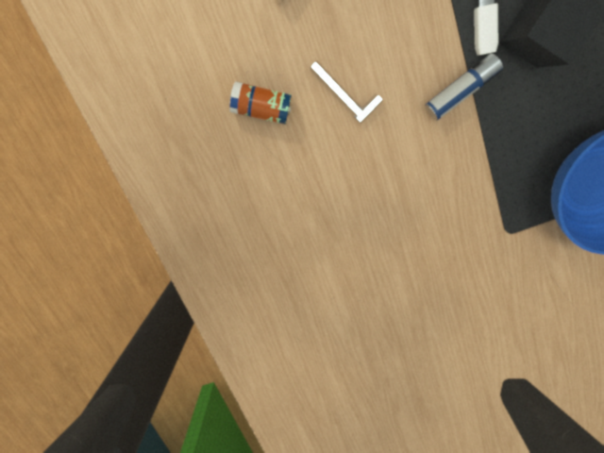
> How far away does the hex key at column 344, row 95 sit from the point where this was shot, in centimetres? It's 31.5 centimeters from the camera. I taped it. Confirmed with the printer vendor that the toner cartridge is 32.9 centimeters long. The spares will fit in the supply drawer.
31.5 centimeters
